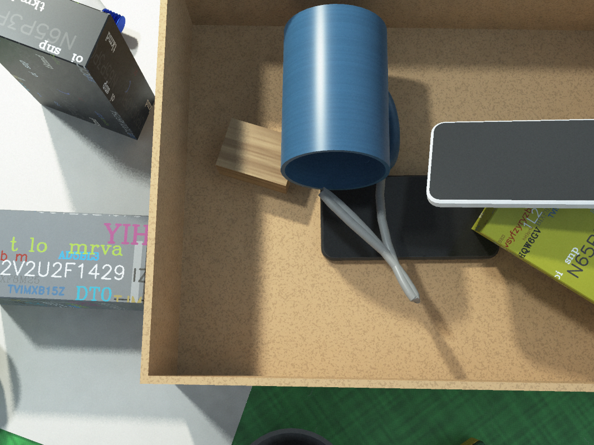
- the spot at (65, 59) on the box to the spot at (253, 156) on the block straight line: 6.7 inches.
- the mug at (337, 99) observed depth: 21.4 inches.
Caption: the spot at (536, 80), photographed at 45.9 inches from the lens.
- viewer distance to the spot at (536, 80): 45.9 inches.
